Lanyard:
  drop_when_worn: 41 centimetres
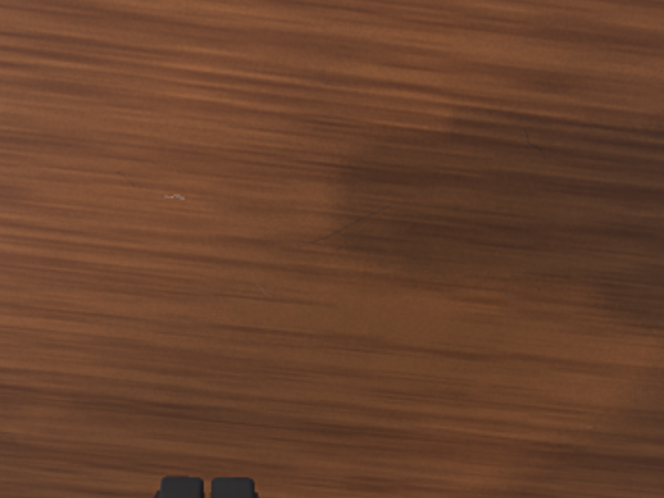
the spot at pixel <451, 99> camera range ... 23.2 centimetres
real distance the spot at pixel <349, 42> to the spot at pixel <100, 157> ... 6 centimetres
